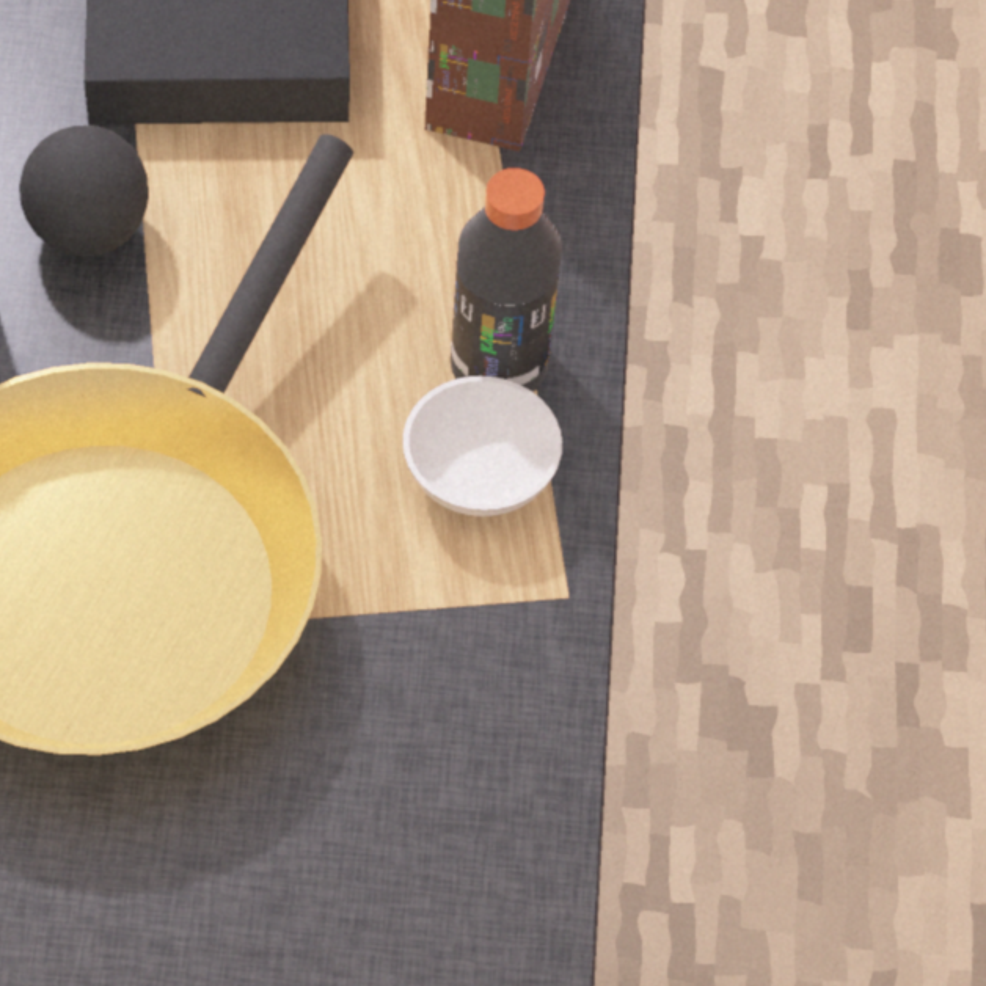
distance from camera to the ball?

That's 1.64m.

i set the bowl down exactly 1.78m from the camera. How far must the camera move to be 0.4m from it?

That comes to 1.38m.

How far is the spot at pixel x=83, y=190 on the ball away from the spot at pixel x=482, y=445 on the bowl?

Straight line: 0.29m.

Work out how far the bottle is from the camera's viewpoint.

It's 1.7m away.

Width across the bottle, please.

0.06m

